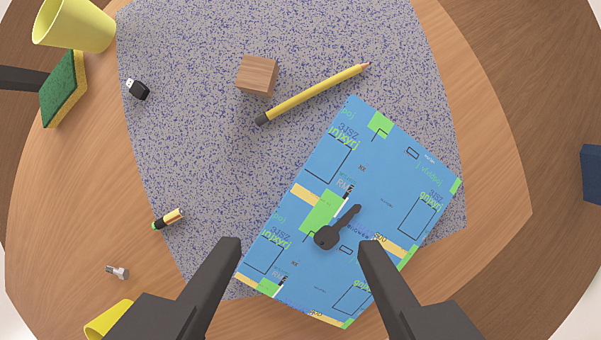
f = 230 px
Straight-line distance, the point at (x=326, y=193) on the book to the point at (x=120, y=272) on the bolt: 28.1cm.
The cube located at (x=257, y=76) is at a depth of 17.3cm.
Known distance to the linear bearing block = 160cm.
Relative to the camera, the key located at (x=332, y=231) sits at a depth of 19.5cm.
